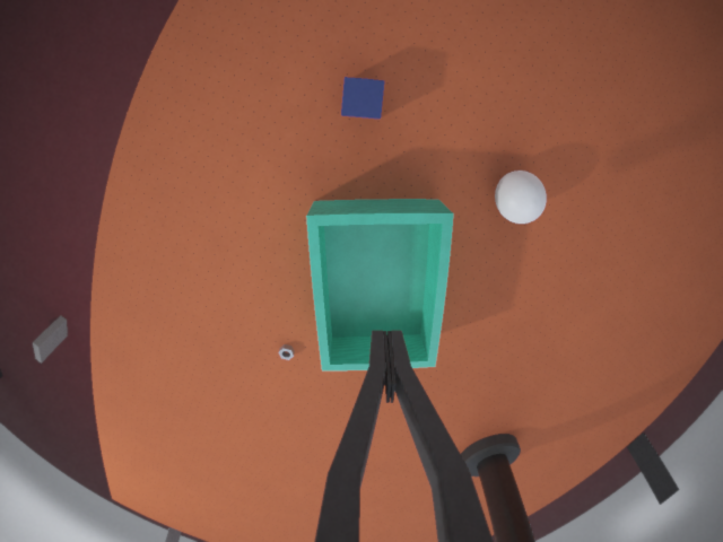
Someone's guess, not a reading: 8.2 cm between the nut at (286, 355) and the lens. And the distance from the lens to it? 29.7 cm
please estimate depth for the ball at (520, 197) 20 cm
